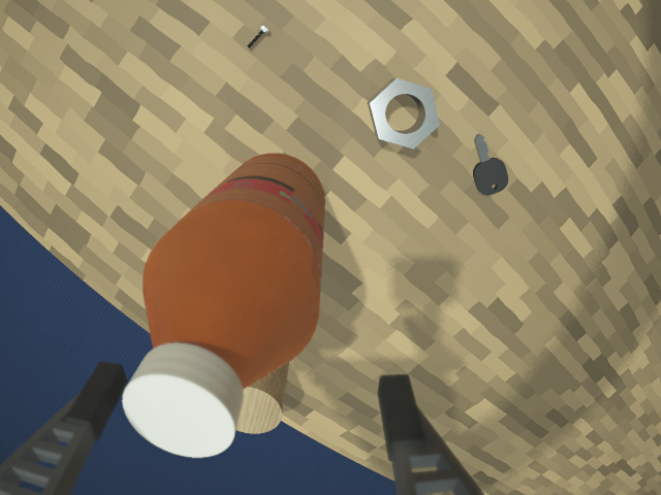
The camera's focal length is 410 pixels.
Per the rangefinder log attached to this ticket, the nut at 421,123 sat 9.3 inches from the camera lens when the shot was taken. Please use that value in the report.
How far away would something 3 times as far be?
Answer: That would be 27.9 inches.
